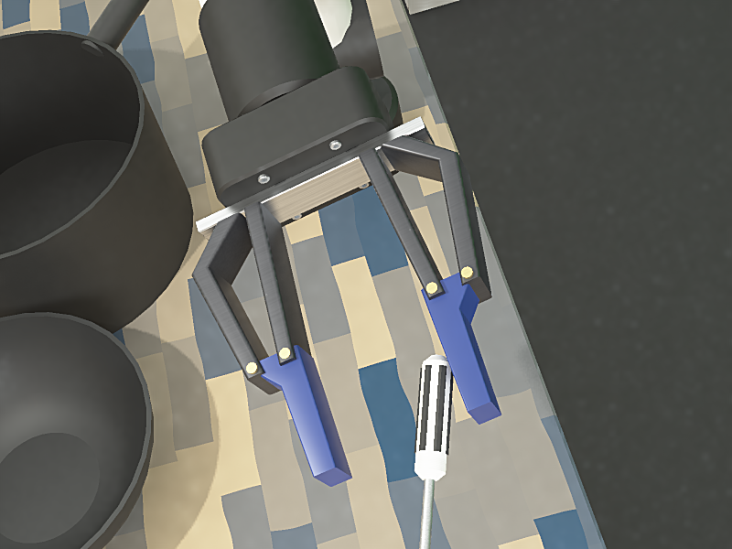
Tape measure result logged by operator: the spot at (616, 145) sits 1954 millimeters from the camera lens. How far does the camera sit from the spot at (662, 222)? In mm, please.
1847 millimeters.
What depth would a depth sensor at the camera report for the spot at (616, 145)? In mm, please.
1954 millimeters.
